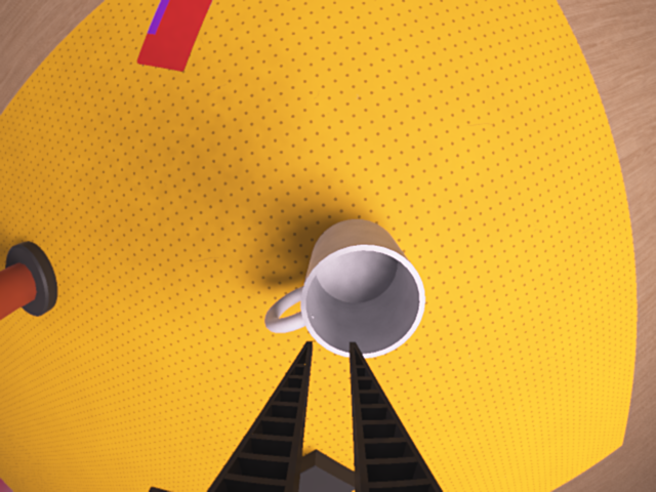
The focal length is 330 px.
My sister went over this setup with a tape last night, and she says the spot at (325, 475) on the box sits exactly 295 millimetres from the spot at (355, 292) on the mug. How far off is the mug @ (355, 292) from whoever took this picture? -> 370 millimetres
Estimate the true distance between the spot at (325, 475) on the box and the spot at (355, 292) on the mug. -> 295 millimetres
